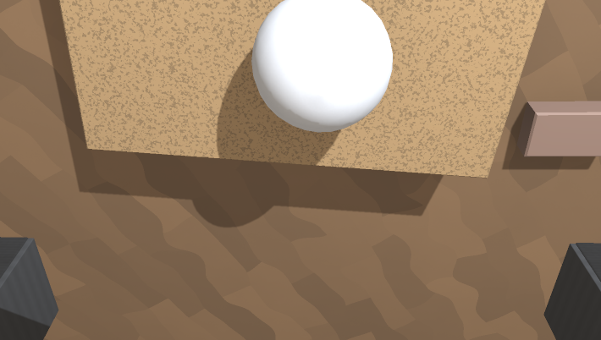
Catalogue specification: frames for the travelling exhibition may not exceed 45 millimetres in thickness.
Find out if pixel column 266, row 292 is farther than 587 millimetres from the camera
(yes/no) No.
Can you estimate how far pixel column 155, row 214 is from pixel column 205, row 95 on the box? Around 132 millimetres.
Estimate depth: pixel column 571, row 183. Around 325 millimetres.
